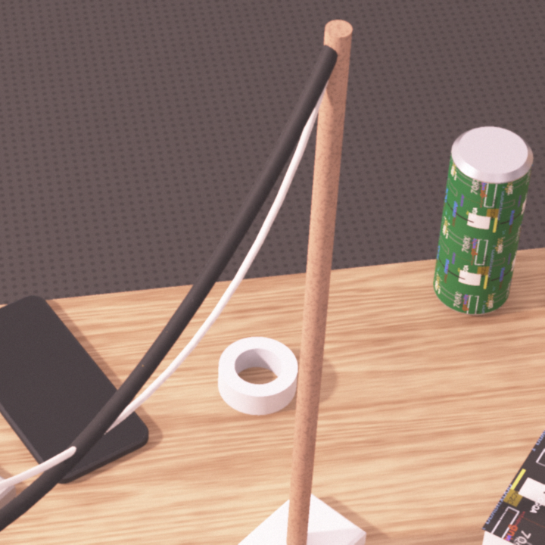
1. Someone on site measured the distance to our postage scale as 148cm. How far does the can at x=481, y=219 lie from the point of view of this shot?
~138cm
